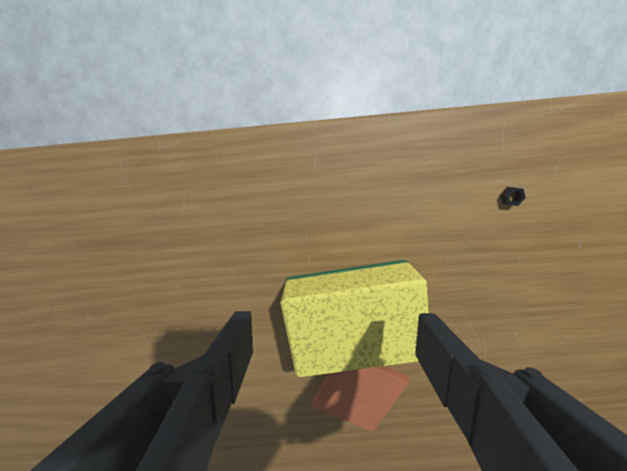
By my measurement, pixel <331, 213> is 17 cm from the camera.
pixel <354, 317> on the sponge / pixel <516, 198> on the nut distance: 12.4 cm
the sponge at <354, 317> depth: 15.1 cm
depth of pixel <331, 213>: 17 cm
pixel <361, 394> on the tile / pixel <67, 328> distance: 21.8 cm
